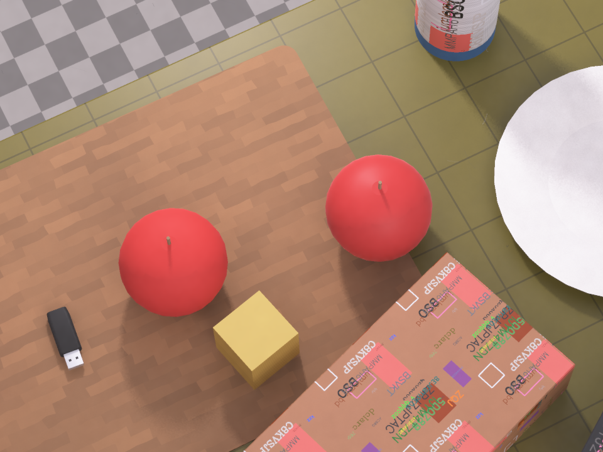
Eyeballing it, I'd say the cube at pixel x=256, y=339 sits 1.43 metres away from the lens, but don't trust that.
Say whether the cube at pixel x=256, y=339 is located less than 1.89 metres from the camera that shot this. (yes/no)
Yes
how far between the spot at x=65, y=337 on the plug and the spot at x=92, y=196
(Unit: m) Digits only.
0.12
